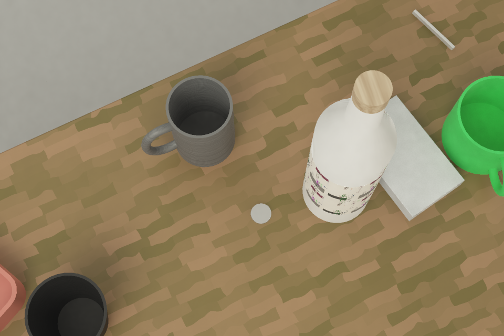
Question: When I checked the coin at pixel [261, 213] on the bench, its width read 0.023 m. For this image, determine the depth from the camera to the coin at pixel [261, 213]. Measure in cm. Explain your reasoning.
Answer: Physical size = 2.3 cm, as given
Edges: (250, 213), (271, 213)
Size in the image = 271 − 250 = 21 px
Focal length ≈ 800 px
Distance = focal length × physical size ÷ size in the image = 800 × 2.3 ÷ 21 = 87.6 cm
